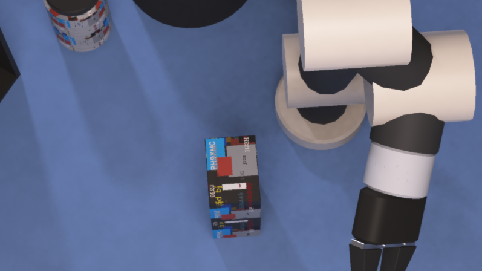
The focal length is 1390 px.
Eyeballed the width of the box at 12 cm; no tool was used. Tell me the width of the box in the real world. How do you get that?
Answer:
Depth ≈ 165.6 cm
Endpoints: (208, 188), (259, 185)
Size in the image = √((259 − 208)² + (188 − 185)²) = 51 px
True size = depth × size in the image ÷ focal length = 165.6 × 51 ÷ 1390 = 6.1 cm
